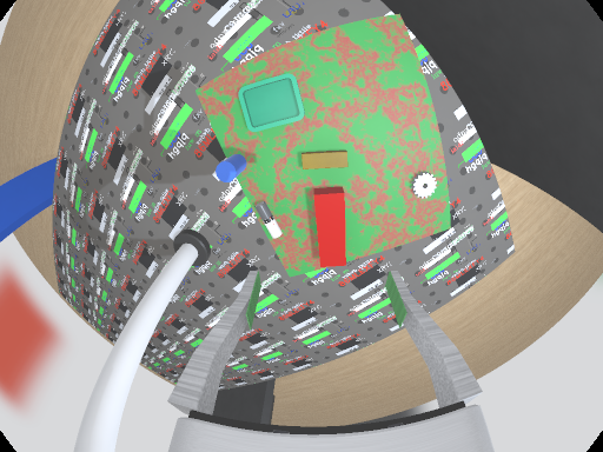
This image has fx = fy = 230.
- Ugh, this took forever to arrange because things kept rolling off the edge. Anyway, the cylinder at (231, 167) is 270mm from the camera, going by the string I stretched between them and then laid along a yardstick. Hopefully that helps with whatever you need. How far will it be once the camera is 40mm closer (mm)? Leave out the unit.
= 230
